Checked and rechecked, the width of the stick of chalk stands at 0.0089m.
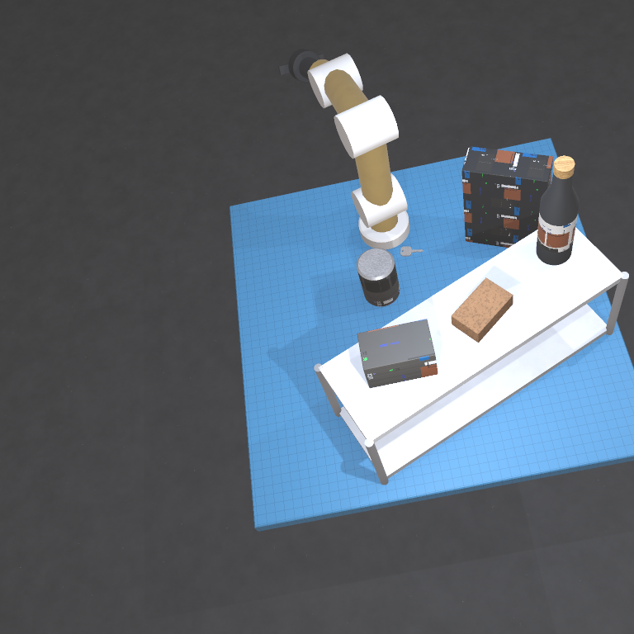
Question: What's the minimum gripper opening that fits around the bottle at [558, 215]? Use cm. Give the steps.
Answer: Depth ≈ 122.3 cm
Opposite edges: (540, 208), (577, 212)
Size in pixels = sqrt((577 - 540)^2 + (212 - 208)^2) = 37 px
Focal length ≈ 780 px
Physical size = depth * size in pixels / focal length = 122.3 * 37 / 780 = 5.8 cm
